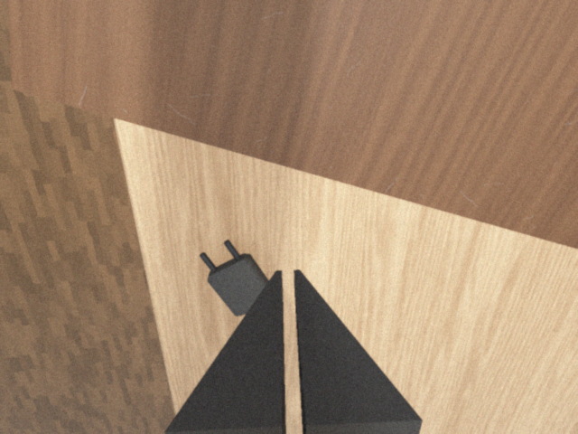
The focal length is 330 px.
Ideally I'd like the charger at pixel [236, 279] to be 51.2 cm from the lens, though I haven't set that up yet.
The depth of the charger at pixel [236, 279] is 21.7 cm.
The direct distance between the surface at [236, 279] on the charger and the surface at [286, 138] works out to 9.7 cm.
